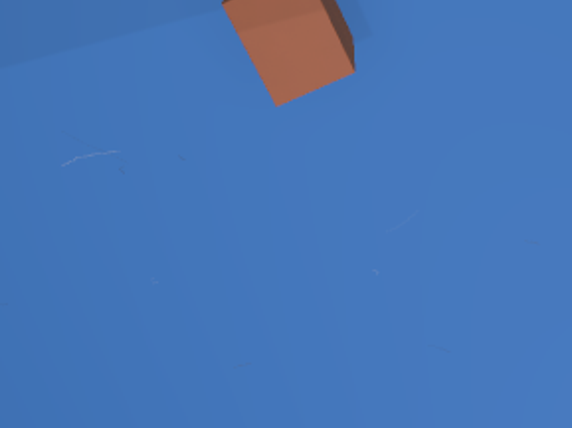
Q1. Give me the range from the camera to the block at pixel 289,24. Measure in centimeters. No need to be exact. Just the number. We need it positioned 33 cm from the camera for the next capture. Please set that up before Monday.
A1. 39

